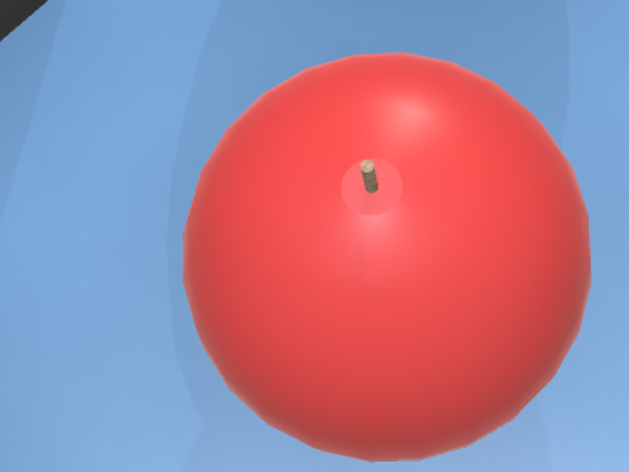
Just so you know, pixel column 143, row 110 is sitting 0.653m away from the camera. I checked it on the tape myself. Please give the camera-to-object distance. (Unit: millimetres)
653 millimetres.
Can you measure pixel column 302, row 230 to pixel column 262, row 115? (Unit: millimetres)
I get 27 millimetres.
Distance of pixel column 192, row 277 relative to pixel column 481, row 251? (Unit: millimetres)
It comes to 53 millimetres.
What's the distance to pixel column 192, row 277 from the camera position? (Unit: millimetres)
590 millimetres.
